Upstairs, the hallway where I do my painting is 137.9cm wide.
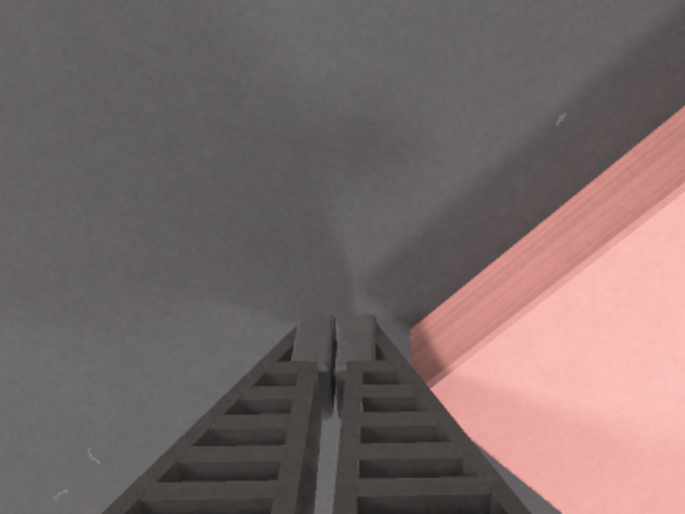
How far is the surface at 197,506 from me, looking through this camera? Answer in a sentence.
It's roughly 9.3cm from the lens.

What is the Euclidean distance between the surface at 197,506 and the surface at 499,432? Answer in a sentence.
It comes to 5.5cm.

